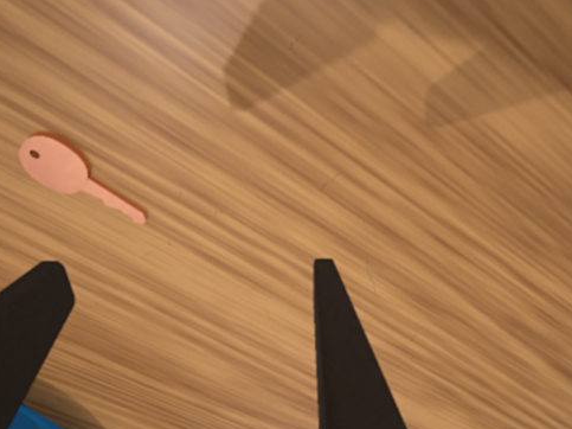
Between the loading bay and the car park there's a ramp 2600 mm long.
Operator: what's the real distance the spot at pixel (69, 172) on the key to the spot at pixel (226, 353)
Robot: Approximately 138 mm
